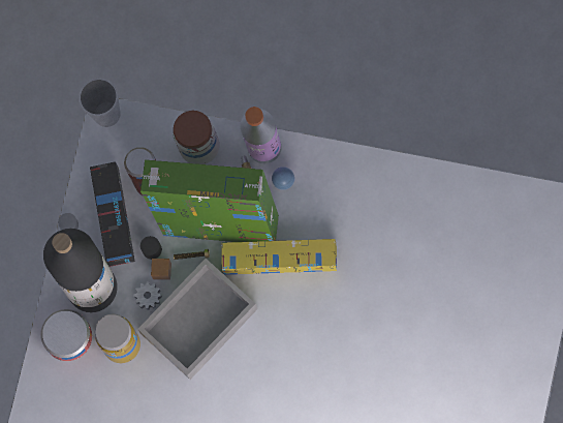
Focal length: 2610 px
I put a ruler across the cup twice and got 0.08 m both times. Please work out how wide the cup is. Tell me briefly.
In reality, the cup is 0.08 m wide.

